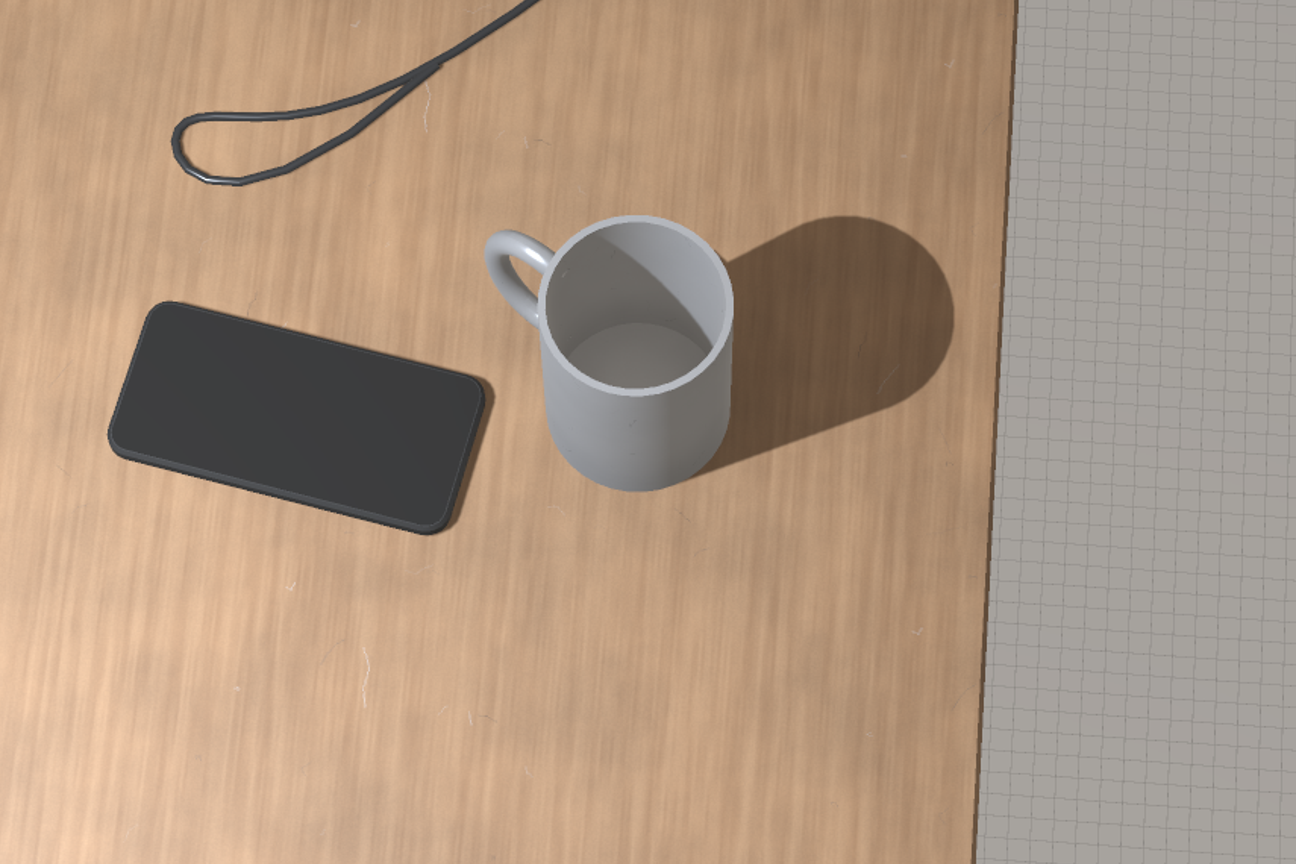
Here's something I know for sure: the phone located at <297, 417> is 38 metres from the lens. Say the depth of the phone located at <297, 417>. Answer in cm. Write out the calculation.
38 metres can't be right, so I'll go by the picture.
Actual size ≈ 6.9 cm
Edges: (276, 496), (316, 337)
Size in the image = √((316 - 276)² + (496 - 337)²) = 164 px
Focal length ≈ 4070 px
Depth = focal length × actual size / size in the image = 4070 × 6.9 / 164 = 171.2 cm
